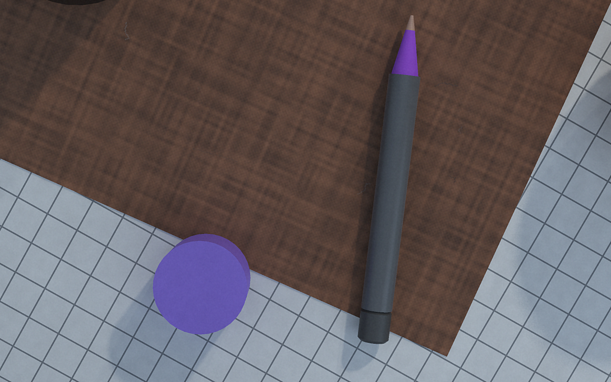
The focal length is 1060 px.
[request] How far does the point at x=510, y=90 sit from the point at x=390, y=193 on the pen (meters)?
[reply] Roughly 0.055 meters
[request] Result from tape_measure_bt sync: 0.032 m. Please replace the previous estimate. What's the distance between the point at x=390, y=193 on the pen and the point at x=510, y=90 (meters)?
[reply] 0.032 meters
